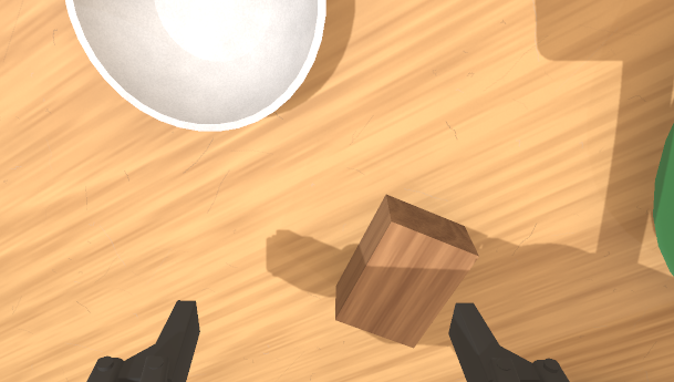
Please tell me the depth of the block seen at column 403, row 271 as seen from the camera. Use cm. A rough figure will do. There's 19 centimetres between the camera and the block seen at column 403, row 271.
19 centimetres
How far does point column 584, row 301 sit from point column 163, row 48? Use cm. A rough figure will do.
approximately 22 centimetres
